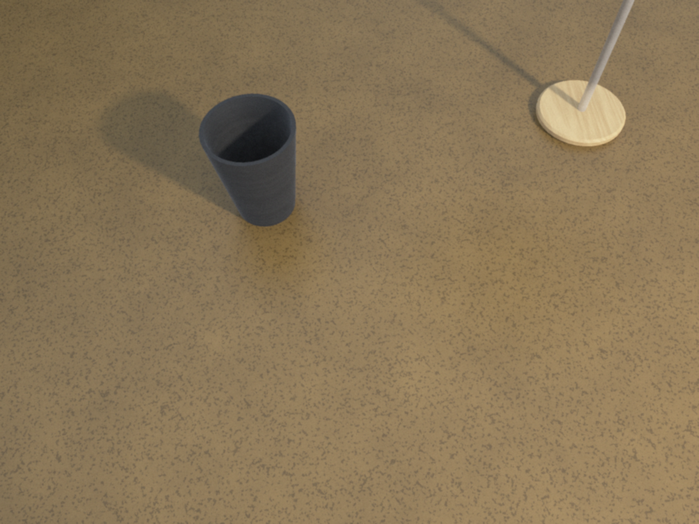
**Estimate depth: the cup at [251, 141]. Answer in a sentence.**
The cup at [251, 141] sits about 44.7 centimetres away.

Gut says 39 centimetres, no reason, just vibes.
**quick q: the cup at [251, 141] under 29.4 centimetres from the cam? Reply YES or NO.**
NO

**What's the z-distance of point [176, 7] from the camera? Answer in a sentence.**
I'd say 60.9 centimetres.

